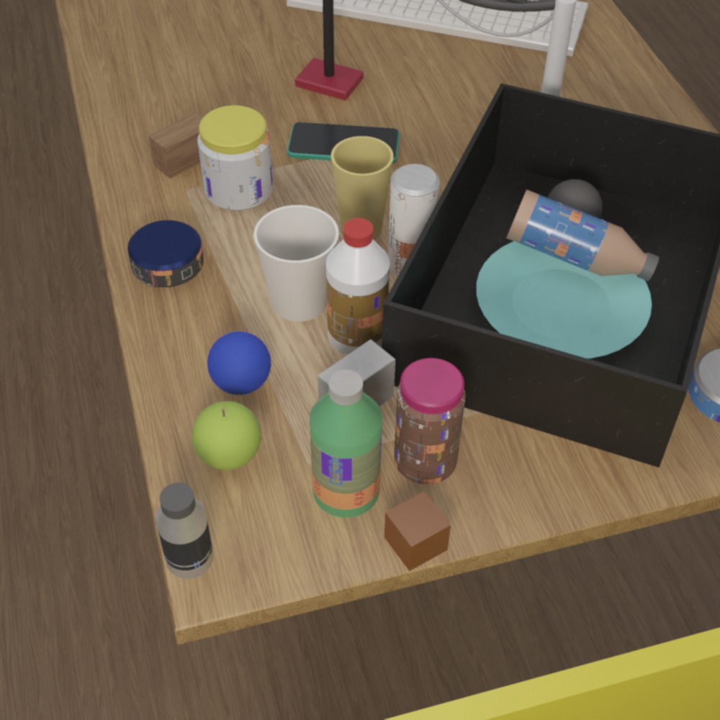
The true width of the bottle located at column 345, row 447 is 64 mm.
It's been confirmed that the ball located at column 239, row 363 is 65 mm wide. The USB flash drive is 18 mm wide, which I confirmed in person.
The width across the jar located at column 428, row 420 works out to 61 mm.
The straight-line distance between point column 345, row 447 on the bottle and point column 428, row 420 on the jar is 84 mm.
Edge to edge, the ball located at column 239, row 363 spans 65 mm.
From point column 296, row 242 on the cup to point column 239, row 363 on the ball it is 187 mm.
